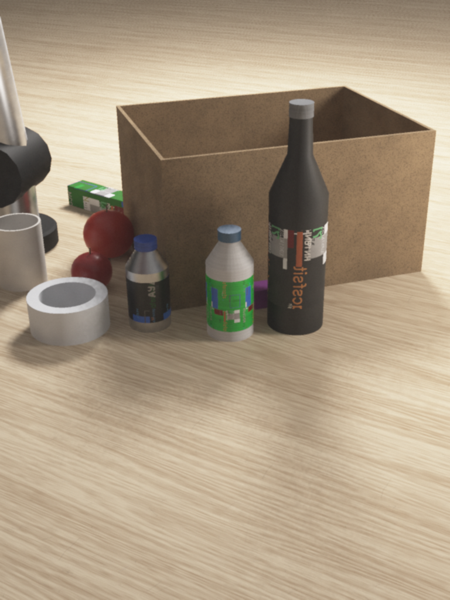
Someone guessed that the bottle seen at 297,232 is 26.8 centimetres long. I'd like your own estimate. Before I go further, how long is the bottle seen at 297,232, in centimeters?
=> 30.5 centimetres
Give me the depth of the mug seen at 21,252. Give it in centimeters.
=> 119.1 centimetres
